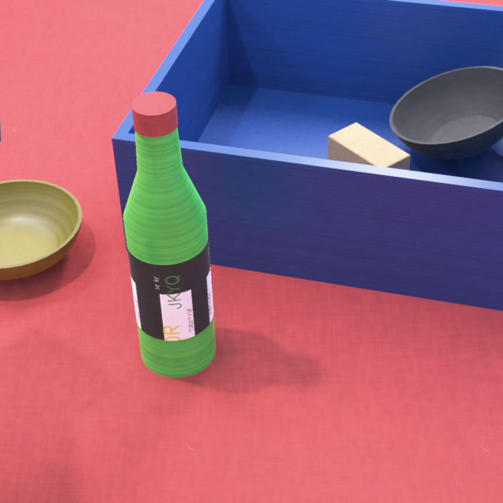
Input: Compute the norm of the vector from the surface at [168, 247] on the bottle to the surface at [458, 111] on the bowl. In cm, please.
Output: Around 42.3 cm.
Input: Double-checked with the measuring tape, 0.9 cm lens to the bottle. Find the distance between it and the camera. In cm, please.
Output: It looks closer to 77.2 cm, so I'd double-check that 0.9 cm.
